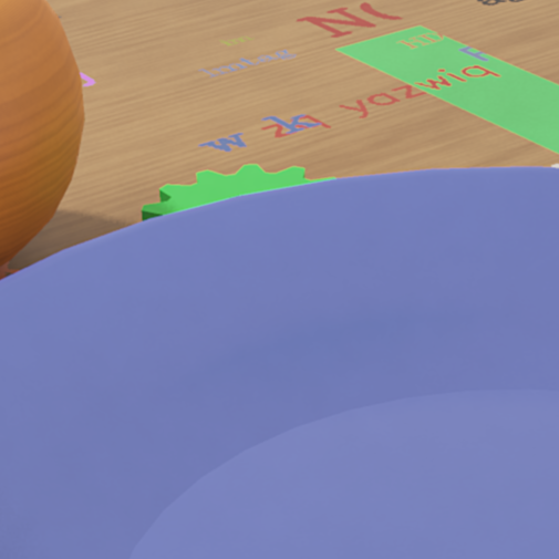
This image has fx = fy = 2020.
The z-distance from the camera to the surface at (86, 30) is 49.9 centimetres.
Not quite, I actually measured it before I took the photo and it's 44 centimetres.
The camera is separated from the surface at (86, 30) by 44 centimetres.
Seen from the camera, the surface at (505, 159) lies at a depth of 36.8 centimetres.
